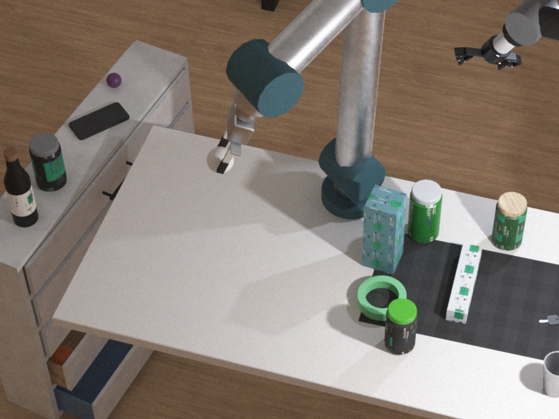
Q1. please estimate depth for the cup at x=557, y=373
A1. Approx. 3 m

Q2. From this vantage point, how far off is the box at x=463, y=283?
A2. Approx. 3.14 m

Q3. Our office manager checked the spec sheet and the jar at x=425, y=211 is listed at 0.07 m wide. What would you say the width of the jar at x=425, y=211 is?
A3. 0.07 m

